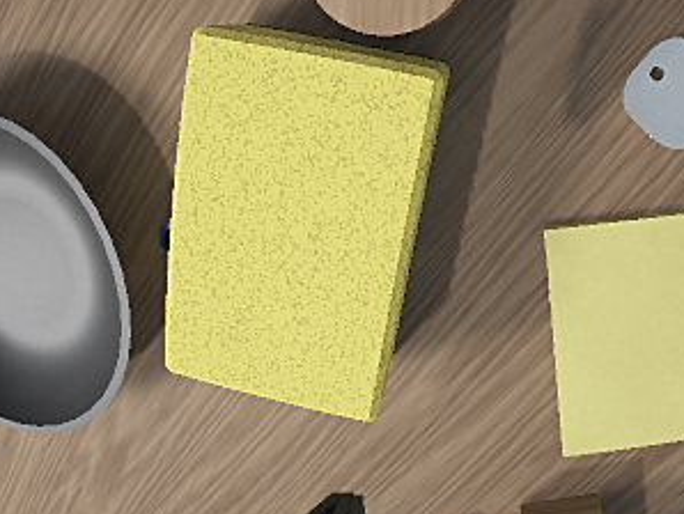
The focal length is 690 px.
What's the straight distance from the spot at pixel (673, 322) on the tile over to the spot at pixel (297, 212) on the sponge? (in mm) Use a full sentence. In the real scene, the spot at pixel (673, 322) on the tile and the spot at pixel (297, 212) on the sponge are separated by 113 mm, point to point.
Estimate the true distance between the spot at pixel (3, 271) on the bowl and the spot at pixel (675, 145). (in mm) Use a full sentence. Measured point to point, the spot at pixel (3, 271) on the bowl and the spot at pixel (675, 145) are 219 mm apart.
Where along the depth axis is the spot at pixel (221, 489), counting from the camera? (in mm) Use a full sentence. The z-distance from the camera to the spot at pixel (221, 489) is 240 mm.
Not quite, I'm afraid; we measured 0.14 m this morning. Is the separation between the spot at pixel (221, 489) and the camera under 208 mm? Yes
